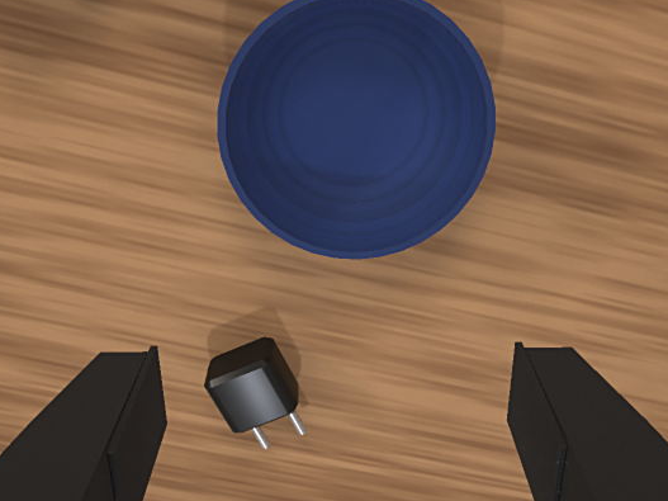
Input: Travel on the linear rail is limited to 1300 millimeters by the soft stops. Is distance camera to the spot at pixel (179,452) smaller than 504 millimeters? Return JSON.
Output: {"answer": true}
